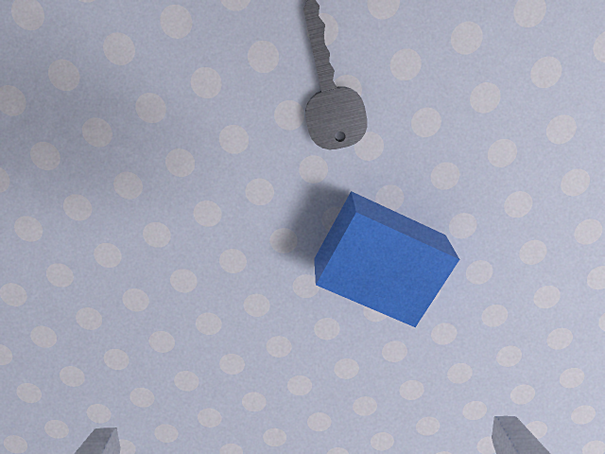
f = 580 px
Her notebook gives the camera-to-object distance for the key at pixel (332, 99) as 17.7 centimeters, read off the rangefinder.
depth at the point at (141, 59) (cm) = 17.5
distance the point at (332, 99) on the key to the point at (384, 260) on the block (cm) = 5.2
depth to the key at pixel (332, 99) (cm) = 17.7
